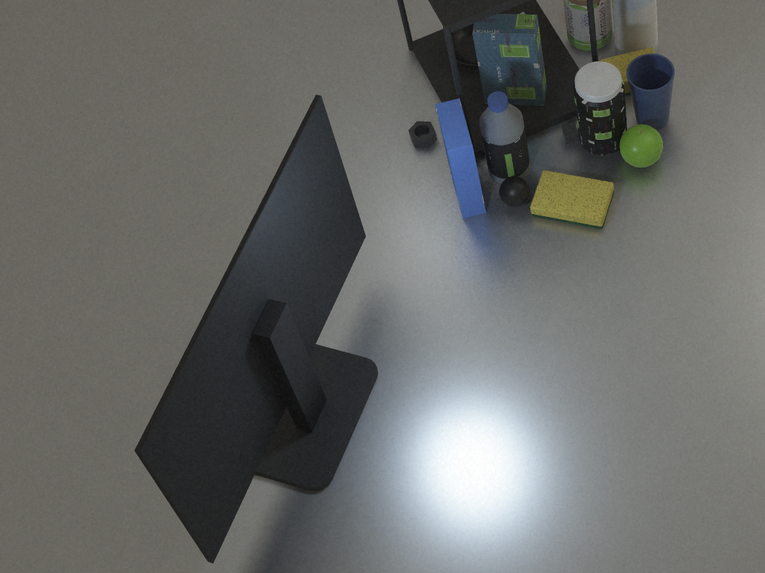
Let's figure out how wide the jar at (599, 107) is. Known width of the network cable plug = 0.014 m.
0.07 m.
